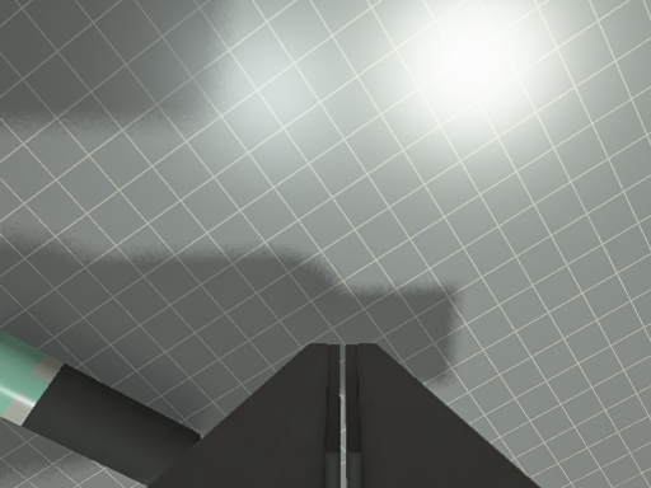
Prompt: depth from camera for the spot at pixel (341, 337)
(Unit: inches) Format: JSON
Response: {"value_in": 4.6}

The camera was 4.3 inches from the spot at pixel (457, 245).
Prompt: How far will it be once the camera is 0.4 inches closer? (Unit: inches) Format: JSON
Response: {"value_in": 3.9}

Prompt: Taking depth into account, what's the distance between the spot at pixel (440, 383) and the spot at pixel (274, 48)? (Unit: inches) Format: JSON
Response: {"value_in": 3.2}

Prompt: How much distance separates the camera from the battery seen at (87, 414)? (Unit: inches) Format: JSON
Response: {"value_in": 4.1}

